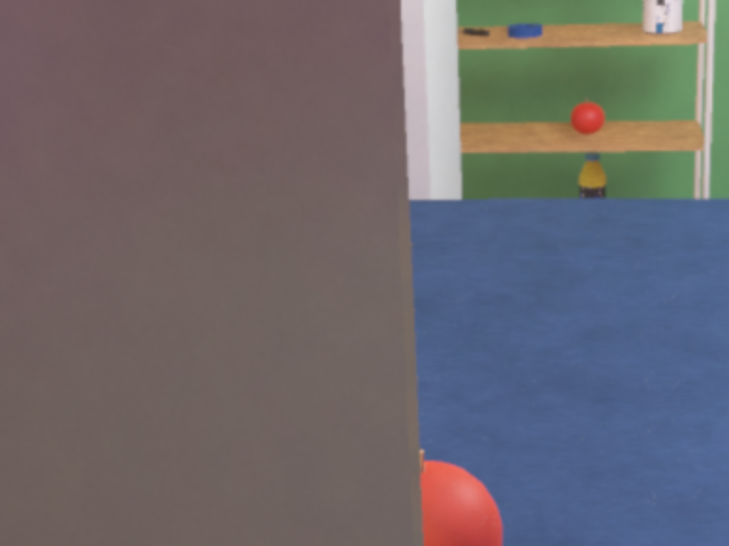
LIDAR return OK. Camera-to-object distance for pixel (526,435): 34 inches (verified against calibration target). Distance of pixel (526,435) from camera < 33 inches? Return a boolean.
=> false
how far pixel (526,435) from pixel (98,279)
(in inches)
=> 19 inches
